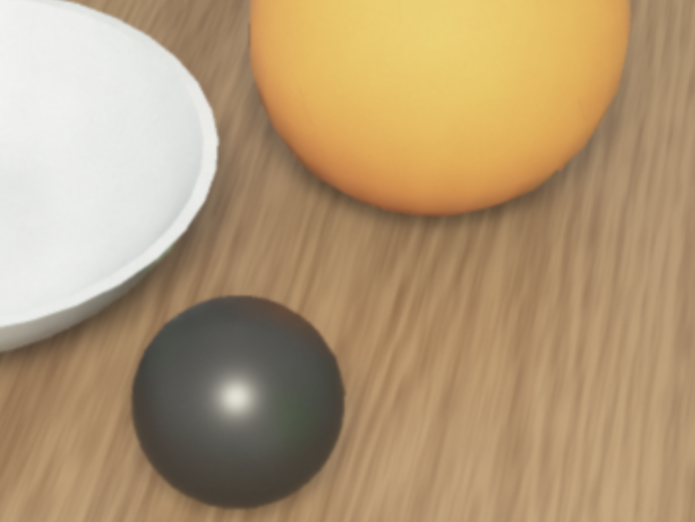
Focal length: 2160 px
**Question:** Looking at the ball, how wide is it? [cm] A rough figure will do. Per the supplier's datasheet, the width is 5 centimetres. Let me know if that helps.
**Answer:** 5 centimetres

